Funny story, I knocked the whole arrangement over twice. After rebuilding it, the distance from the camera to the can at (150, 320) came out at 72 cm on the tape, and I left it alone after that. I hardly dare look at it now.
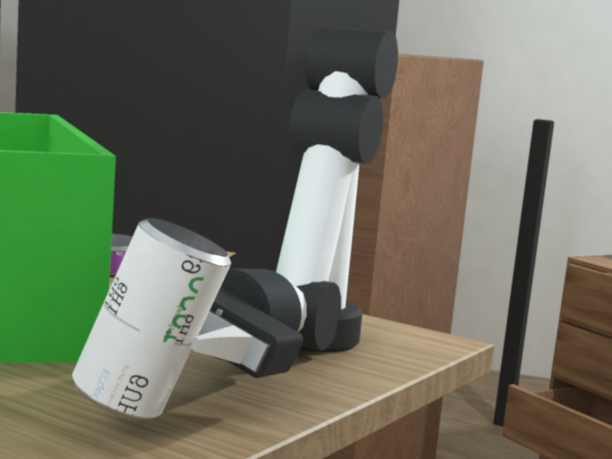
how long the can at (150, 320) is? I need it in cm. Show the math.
Depth ~ 72.0 cm (from the question)
Opposite edges: (109, 412), (190, 230)
Span in pixels = sqrt((190 - 109)**2 + (412 - 230)**2) = 199 px
Focal length ~ 1100 px
Real span = depth * span in pixels / focal length = 72.0 * 199 / 1100 = 13.0 cm
